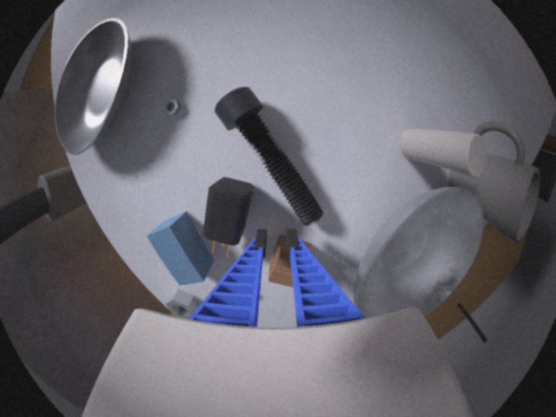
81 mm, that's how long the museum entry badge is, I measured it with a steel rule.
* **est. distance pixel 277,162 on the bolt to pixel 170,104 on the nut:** 109 mm
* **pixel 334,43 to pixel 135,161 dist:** 216 mm
